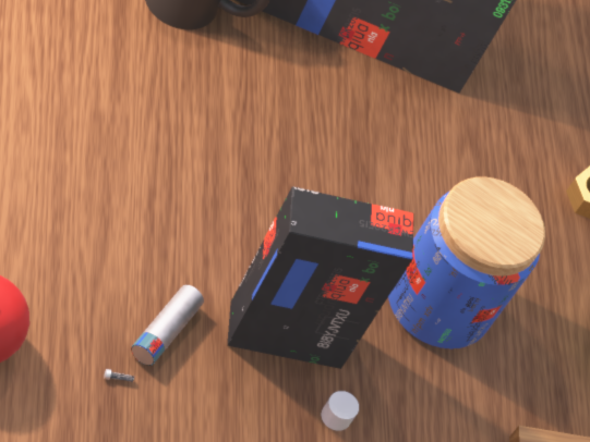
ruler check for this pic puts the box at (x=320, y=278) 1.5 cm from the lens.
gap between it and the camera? Roughly 1.5 m. The 1.5 cm figure must have the wrong number or unit.
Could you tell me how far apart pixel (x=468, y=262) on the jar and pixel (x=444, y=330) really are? Somewhere around 0.09 m.
